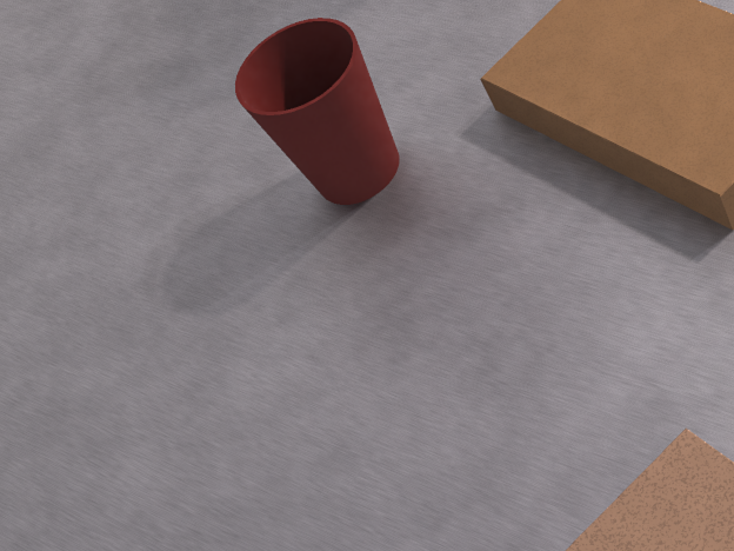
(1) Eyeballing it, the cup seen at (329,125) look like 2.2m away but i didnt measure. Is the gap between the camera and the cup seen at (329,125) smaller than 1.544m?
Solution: yes
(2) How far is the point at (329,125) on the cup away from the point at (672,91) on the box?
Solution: ~0.228m
